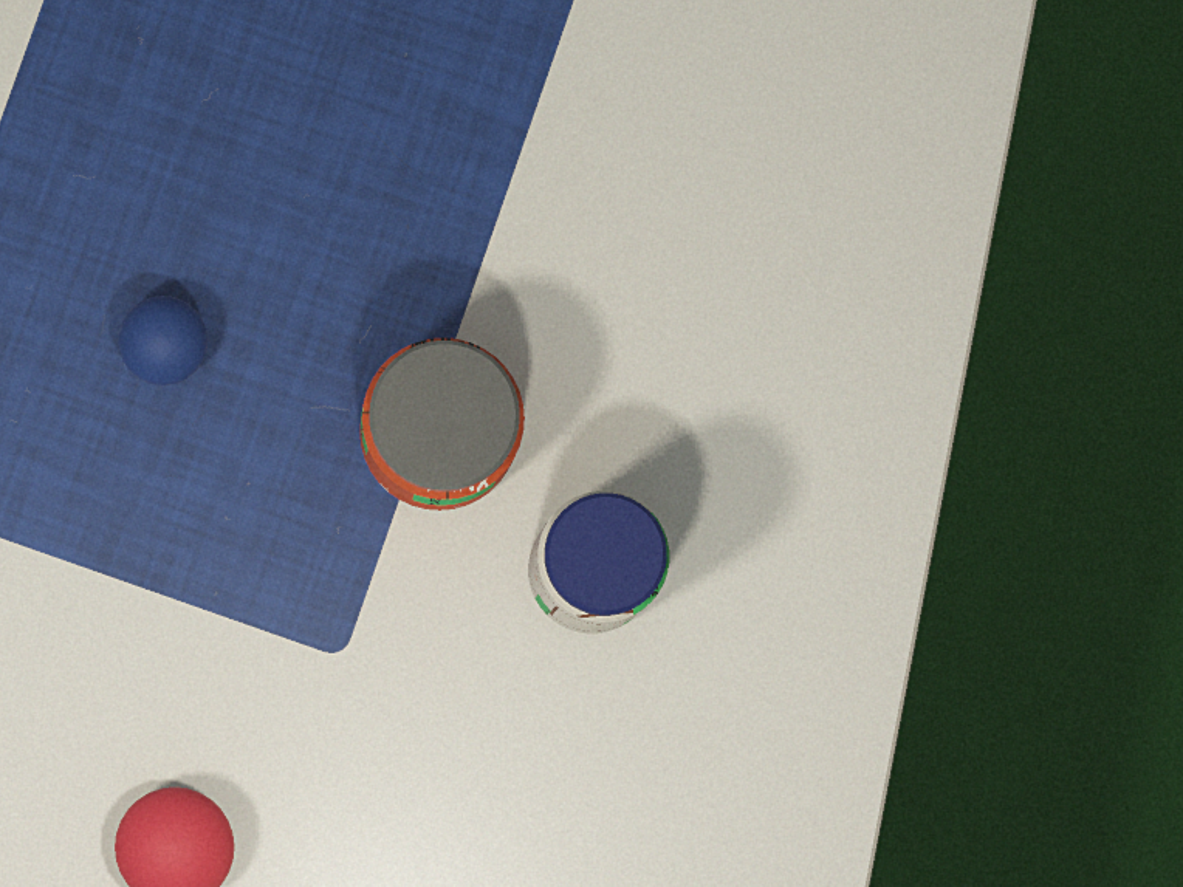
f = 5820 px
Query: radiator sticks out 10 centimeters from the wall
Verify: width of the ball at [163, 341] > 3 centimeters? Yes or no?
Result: Yes
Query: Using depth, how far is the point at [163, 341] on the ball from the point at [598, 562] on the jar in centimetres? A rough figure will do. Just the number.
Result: 24
